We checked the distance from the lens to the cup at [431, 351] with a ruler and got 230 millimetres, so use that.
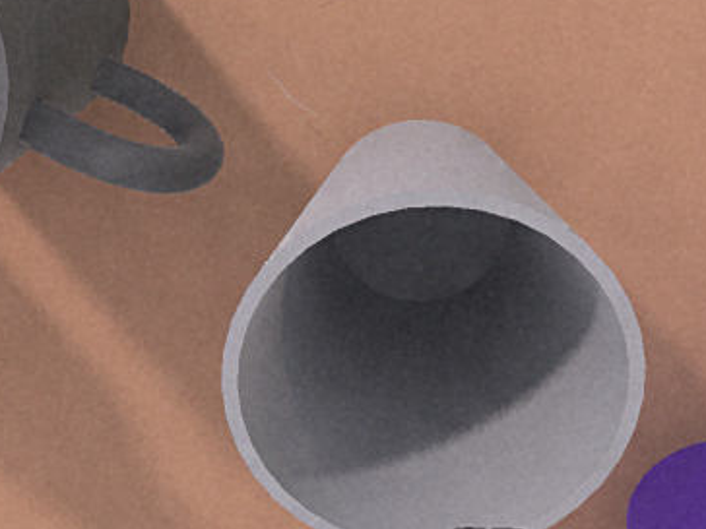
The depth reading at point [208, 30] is 230 millimetres.
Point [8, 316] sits 262 millimetres from the camera.
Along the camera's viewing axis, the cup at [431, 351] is 230 millimetres out.
